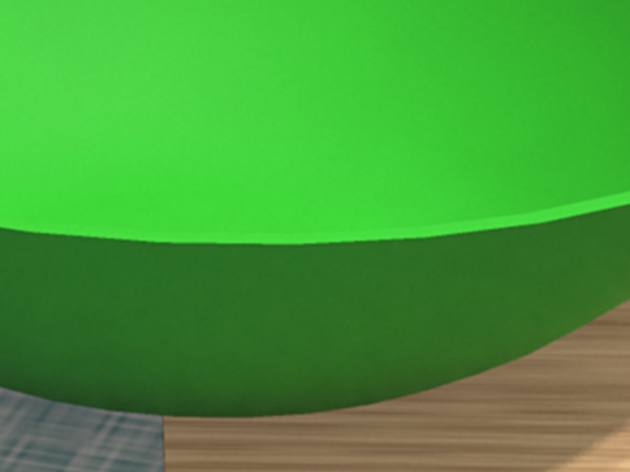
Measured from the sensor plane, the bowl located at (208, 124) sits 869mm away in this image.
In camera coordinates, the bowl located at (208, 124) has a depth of 869mm.
